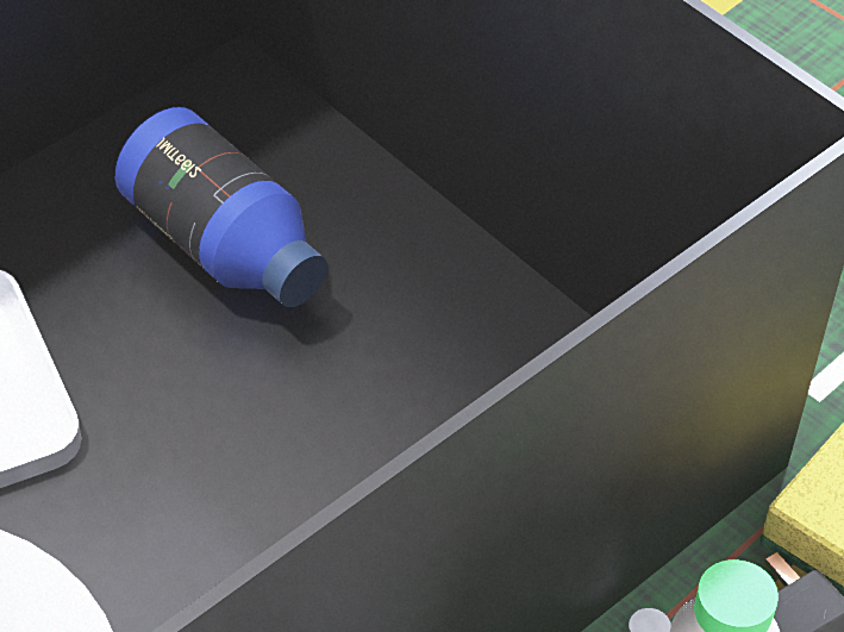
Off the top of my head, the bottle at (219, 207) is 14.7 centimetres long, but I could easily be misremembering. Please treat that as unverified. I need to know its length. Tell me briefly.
The longest visible dimension of the bottle at (219, 207) is 12.2 centimetres.
